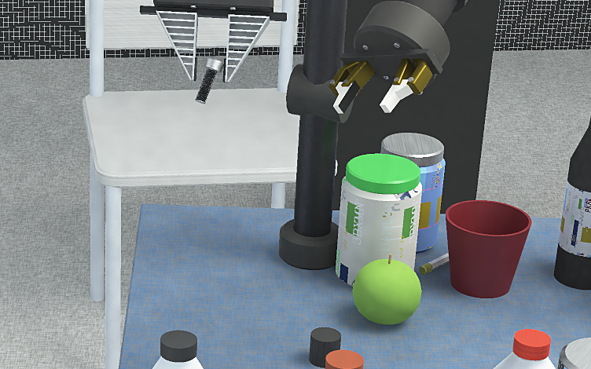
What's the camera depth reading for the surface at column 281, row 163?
2.74 m
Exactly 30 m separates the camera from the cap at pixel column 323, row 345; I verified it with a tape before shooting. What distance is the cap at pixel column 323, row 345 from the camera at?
That 30 m doesn't fit this picture. I'd estimate 1.47 m.
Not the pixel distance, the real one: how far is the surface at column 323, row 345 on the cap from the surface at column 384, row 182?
0.2 m
